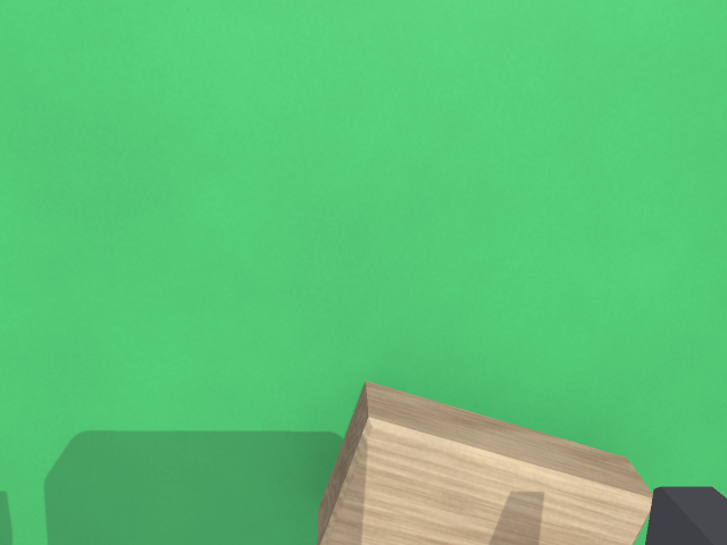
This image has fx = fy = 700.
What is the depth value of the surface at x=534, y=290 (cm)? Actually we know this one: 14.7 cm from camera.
14.7
